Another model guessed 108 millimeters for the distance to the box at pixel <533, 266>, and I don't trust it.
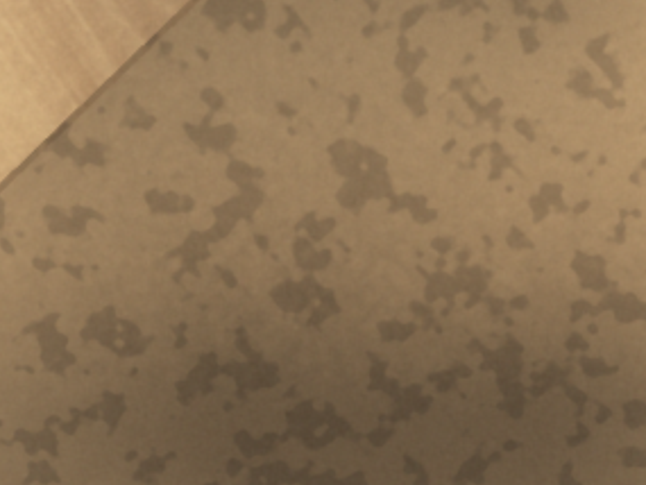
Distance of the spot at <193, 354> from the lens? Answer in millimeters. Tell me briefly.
The spot at <193, 354> has a depth from the camera of 132 millimeters.
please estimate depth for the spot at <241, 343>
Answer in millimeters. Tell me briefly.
Along the camera's viewing axis, the spot at <241, 343> is 131 millimeters out.
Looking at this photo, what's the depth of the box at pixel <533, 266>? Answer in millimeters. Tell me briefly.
The z-distance from the camera to the box at pixel <533, 266> is 126 millimeters.
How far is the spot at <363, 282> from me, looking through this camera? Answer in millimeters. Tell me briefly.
The range from the camera to the spot at <363, 282> is 128 millimeters.
